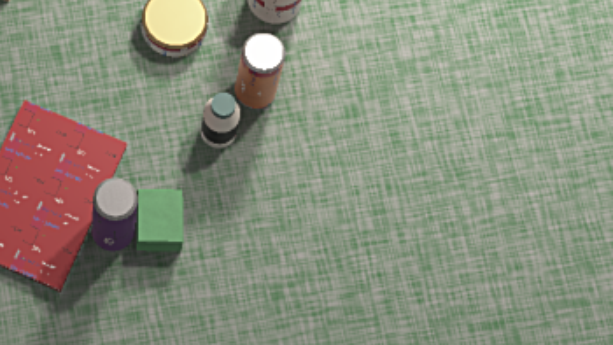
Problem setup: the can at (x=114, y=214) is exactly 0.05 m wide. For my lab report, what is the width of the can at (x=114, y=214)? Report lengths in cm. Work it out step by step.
Real size ≈ 5.0 cm (given)
There's nothing to calculate: the width is 5.0 cm.
